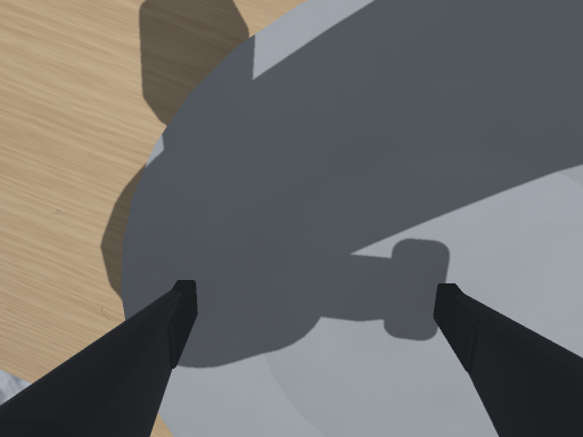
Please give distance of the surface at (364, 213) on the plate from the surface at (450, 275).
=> 4 cm
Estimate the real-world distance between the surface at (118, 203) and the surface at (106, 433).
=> 12 cm
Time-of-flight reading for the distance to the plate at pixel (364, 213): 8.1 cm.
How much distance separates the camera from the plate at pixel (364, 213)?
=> 8.1 cm
